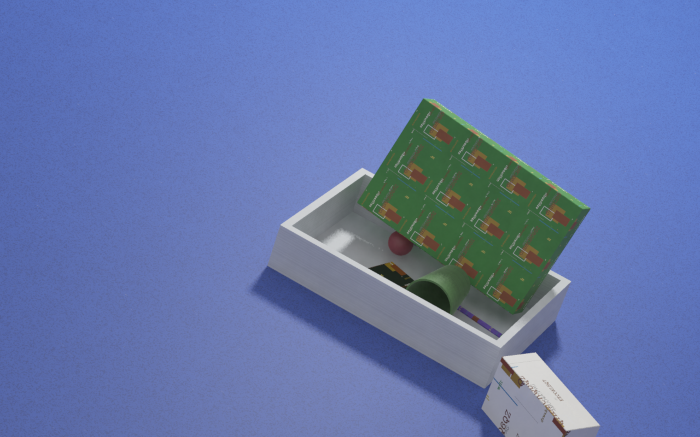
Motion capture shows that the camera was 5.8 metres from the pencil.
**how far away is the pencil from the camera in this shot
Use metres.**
5.8 metres from the camera.

